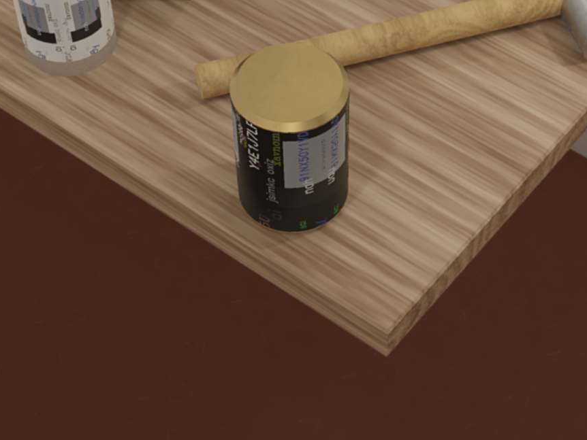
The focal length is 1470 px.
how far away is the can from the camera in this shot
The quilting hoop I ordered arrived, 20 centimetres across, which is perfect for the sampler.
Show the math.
True size ~ 12.5 cm
Edge pixels: (289, 43), (289, 232)
Apparent size = 232 - 43 = 189 px
Depth = focal length * true size / apparent size = 1470 * 12.5 / 189 = 97.2 cm
